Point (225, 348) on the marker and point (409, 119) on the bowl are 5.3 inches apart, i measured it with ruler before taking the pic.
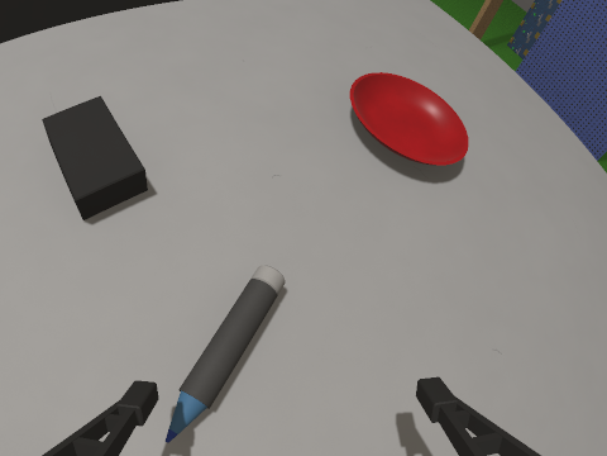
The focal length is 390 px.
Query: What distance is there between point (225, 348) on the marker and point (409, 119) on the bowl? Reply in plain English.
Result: I get 5.3 inches.
